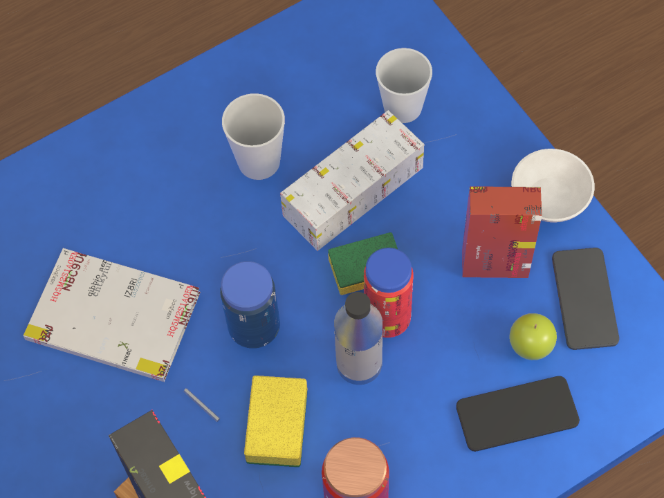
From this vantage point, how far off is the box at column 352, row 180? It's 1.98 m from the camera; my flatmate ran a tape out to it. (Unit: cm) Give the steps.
Distance from the camera = 198.0 cm (from the question)
There's nothing to calculate: the depth is 198.0 cm.
